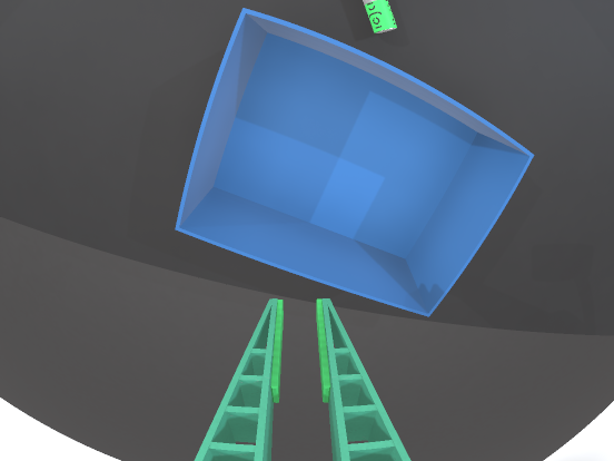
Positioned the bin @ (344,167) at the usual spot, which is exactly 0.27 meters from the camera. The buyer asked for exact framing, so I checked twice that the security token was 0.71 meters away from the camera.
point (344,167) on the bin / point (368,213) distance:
0.05 meters
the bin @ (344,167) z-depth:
0.27 meters
